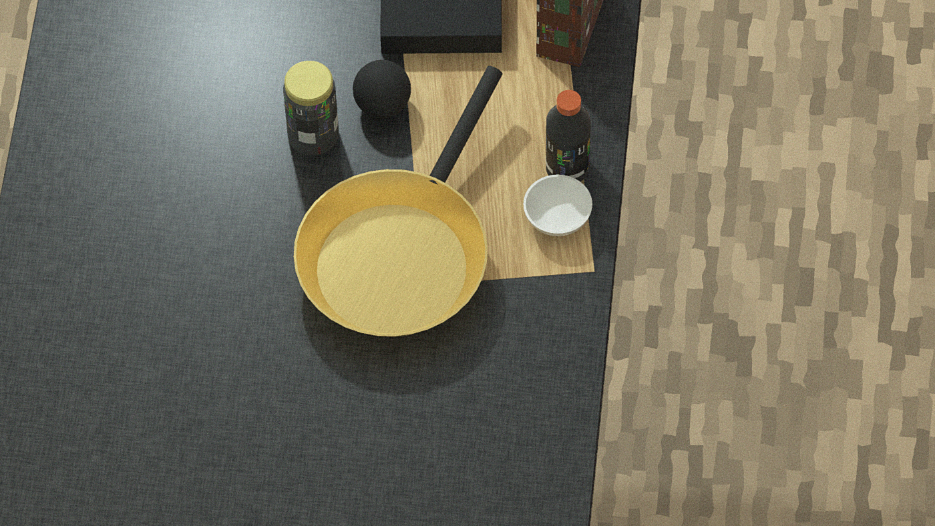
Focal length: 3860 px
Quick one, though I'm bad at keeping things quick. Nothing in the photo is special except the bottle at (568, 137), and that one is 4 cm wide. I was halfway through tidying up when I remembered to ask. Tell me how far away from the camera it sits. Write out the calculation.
Actual size ≈ 4.0 cm (given)
Edge pixels: (546, 135), (590, 136)
Apparent size = √((590 − 546)² + (136 − 135)²) = 44 px
Distance from the camera = focal length × actual size / apparent size = 3860 × 4.0 / 44 = 350.9 cm
